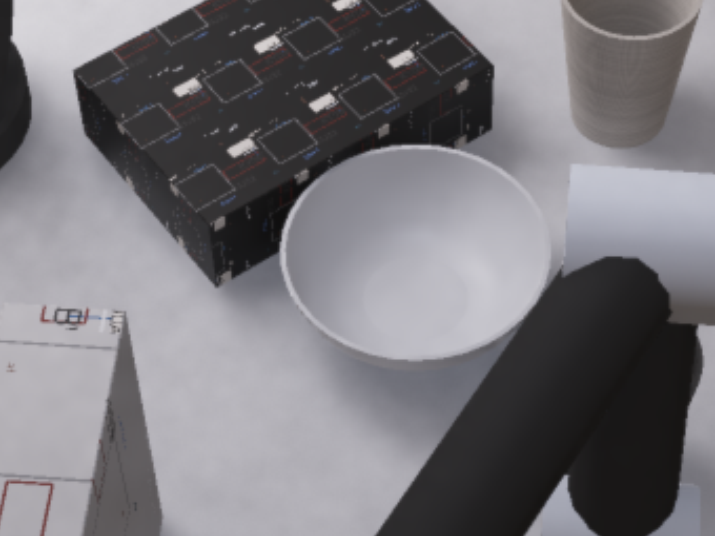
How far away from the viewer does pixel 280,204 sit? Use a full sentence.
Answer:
The range from the camera to pixel 280,204 is 136.6 centimeters.
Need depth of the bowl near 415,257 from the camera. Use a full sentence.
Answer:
Along the camera's viewing axis, the bowl near 415,257 is 139.1 centimeters out.
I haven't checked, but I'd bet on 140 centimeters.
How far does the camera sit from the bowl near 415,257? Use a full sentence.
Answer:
The camera sees the bowl near 415,257 at a depth of 139.1 centimeters.
